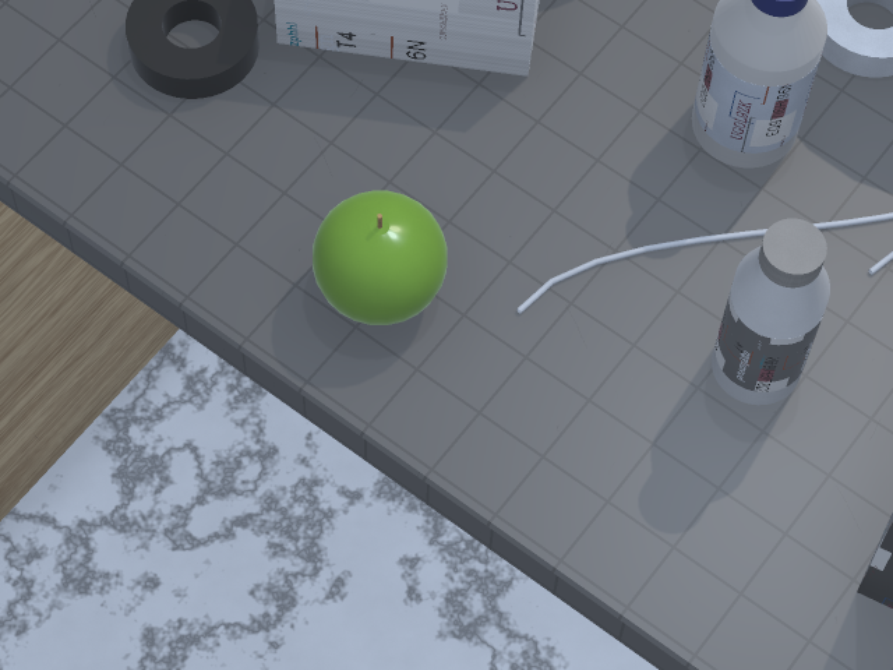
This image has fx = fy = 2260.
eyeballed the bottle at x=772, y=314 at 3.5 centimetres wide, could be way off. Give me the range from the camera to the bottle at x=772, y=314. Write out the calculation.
Physical span ≈ 4.4 cm
Endpoints: (729, 296), (817, 326)
Span in pixels = √((817 - 729)² + (326 - 296)²) = 93 px
Distance = focal length × physical span / span in pixels = 2260 × 4.4 / 93 = 106.9 cm
